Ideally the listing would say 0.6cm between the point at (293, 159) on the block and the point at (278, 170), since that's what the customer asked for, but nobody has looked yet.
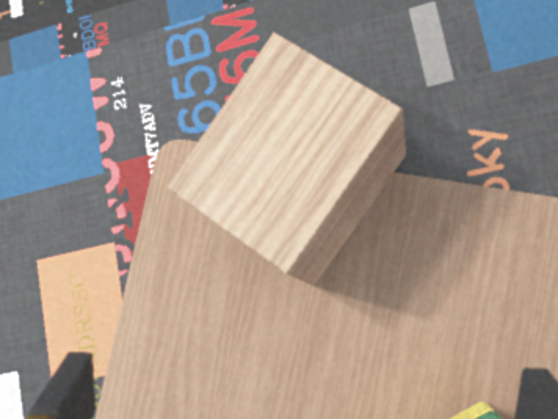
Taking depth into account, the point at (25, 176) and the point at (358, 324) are 17.4cm apart.
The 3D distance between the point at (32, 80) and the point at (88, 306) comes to 11.7cm.
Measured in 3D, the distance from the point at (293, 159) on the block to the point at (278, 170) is 0.7cm.
